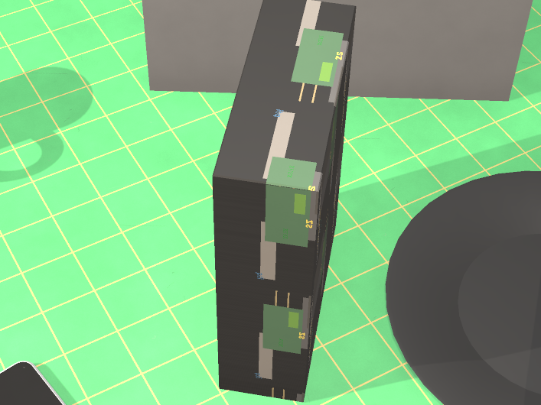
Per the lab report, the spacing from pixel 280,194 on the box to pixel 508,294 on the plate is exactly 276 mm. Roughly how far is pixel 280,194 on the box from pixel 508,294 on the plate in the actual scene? 276 mm
